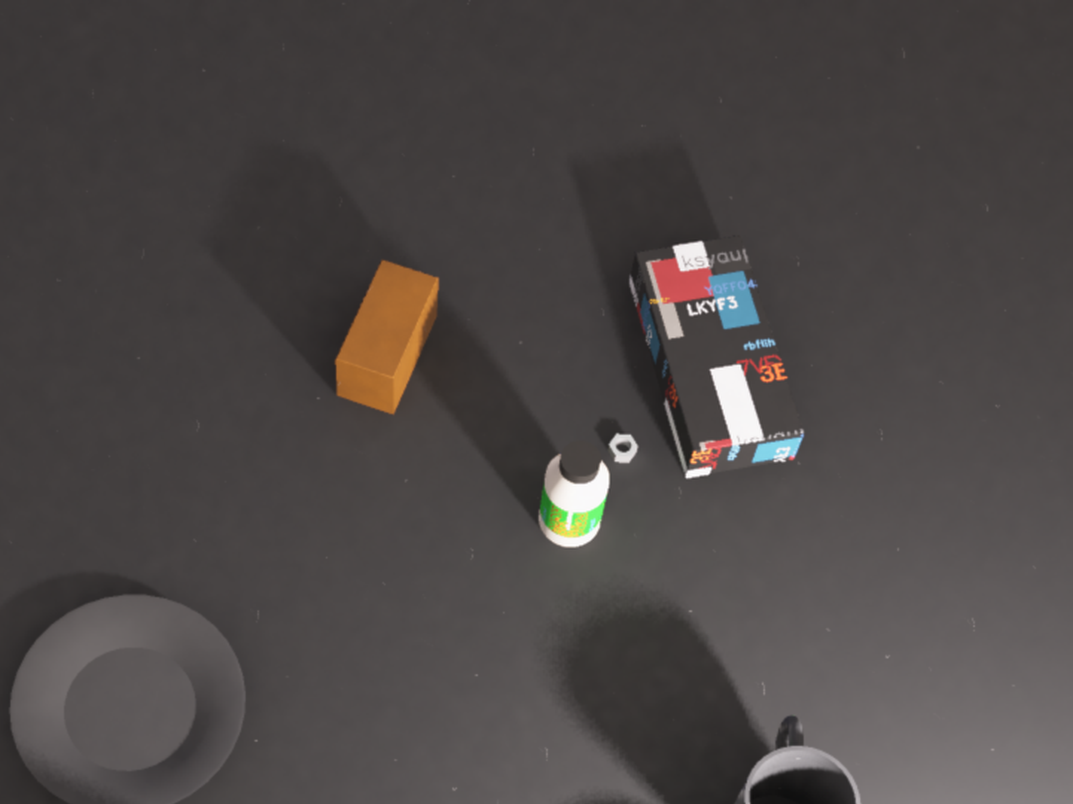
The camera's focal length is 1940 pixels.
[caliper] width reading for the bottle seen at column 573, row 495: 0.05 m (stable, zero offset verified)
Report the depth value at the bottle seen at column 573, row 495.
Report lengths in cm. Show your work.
Physical size ≈ 5.0 cm (as stated)
Edges: (543, 488), (604, 498)
Size in the image = √((604 − 543)² + (498 − 488)²) = 62 px
Depth = focal length × physical size ÷ size in the image = 1940 × 5.0 ÷ 62 = 156.5 cm
